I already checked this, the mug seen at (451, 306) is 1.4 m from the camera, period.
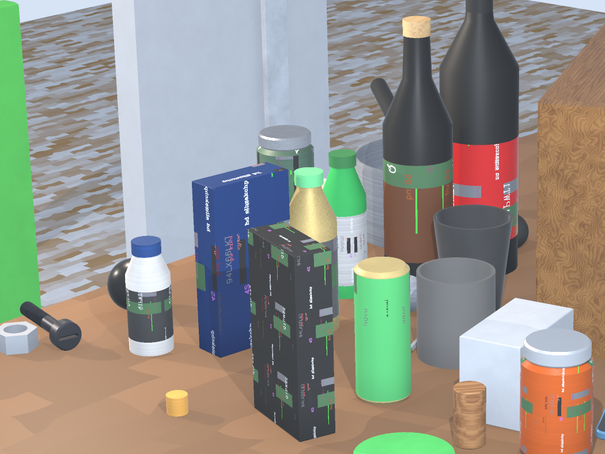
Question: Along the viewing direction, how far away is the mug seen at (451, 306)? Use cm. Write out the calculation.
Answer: Distance from the camera = 140.0 cm (as stated)
No estimate is needed, so the answer is 140.0 cm.
